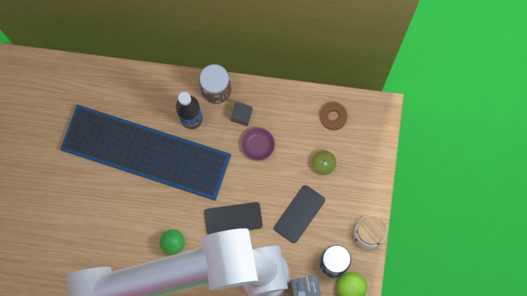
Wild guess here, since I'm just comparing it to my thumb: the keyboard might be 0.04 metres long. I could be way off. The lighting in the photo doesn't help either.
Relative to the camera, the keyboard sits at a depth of 2.76 metres.
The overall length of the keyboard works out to 0.43 metres.
